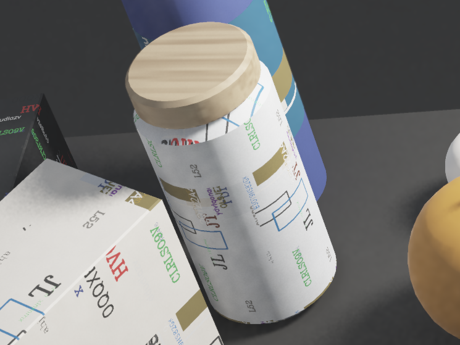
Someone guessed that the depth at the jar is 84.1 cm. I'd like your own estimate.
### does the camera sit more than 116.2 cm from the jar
no

